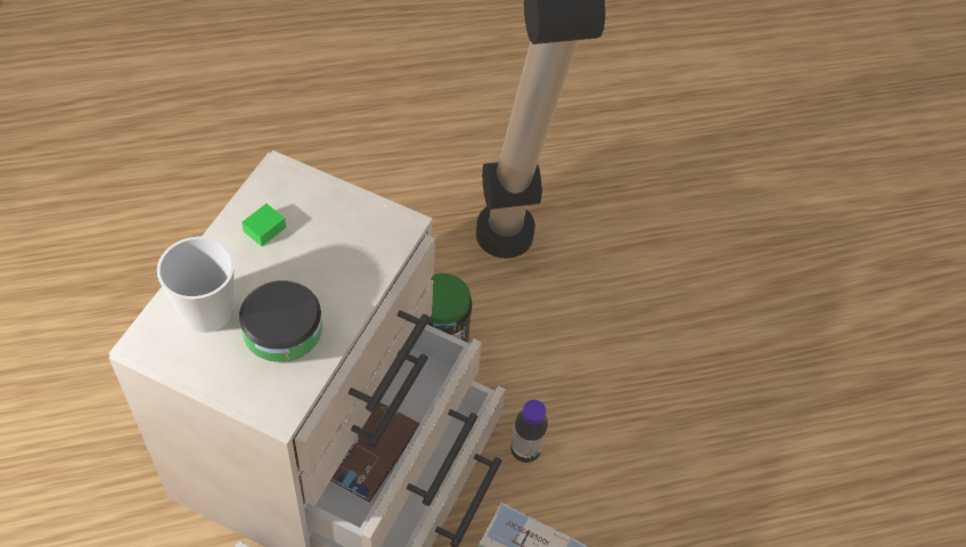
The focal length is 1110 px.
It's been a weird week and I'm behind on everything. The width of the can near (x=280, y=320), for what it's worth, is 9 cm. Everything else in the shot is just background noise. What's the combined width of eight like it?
72 cm
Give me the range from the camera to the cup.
126.5 cm
